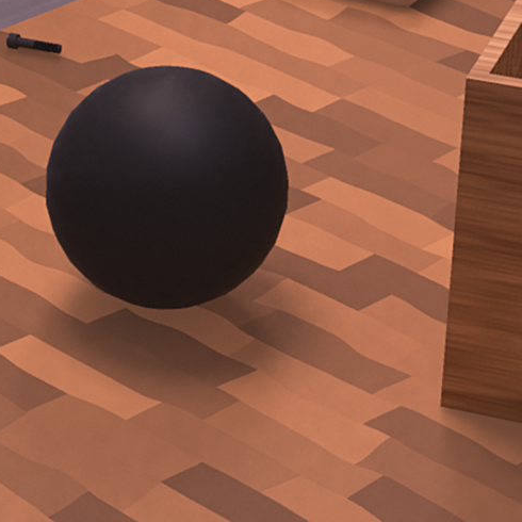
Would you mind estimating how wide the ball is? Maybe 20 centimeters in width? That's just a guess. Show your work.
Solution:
Distance ~ 69.6 cm
Endpoints: (46, 188), (288, 188)
Apparent size = 288 - 46 = 242 px
Focal length ~ 2850 px
True size = distance * apparent size / focal length = 69.6 * 242 / 2850 = 5.9 cm
